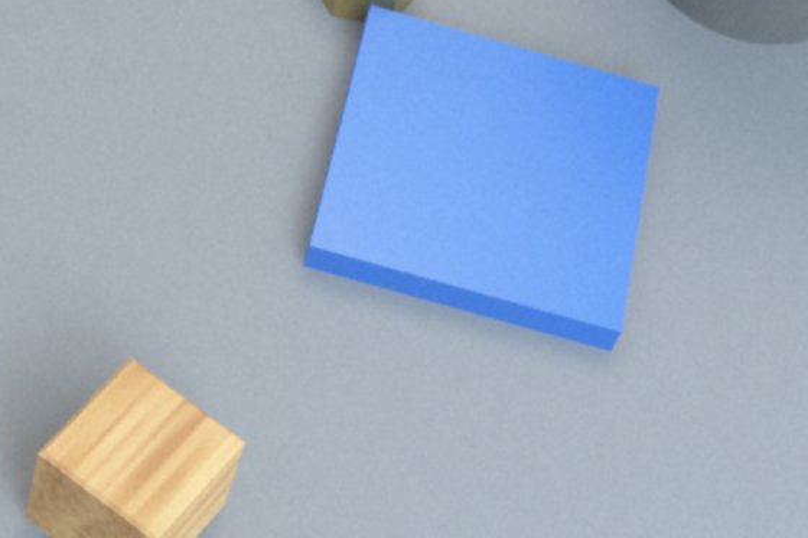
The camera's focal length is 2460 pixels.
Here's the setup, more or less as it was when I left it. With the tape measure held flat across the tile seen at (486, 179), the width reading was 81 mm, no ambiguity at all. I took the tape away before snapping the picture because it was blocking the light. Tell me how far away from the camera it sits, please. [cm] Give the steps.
Real span = 8.1 cm (your figure)
Edge pixels: (336, 135), (638, 219)
Span in the image = sqrt((638 - 336)^2 + (219 - 135)^2) = 313 px
Distance from the camera = focal length * real span / span in the image = 2460 * 8.1 / 313 = 63.7 cm
